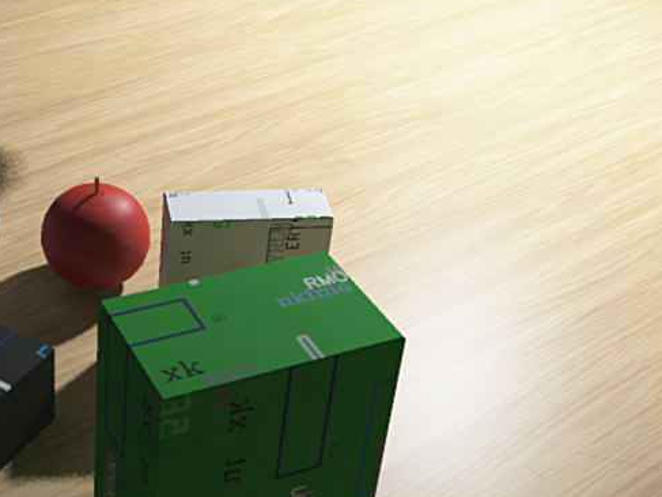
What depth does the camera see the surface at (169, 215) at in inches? 24.8 in.
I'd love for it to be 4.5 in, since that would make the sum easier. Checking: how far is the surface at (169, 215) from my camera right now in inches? 24.8 in.
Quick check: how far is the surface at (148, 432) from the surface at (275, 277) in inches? 3.2 in.
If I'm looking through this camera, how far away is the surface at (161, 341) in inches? 17.2 in.
